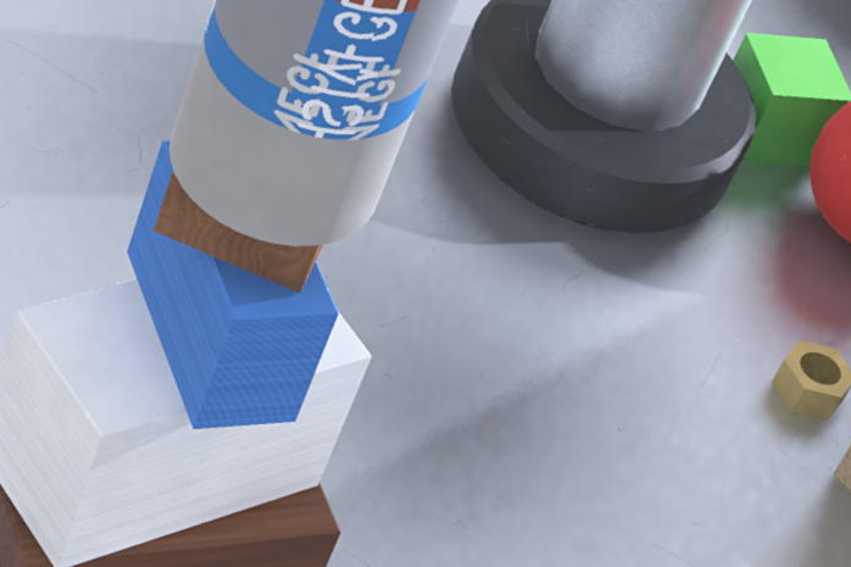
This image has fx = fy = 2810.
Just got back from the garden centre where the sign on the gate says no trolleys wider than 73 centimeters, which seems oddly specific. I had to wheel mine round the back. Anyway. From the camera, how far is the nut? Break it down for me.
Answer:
Real size ≈ 2.6 cm
Opposite edges: (782, 361), (843, 398)
Apparent size = √((843 - 782)² + (398 - 361)²) = 71 px
Distance from the camera = focal length × real size / apparent size = 2810 × 2.6 / 71 = 102.9 cm
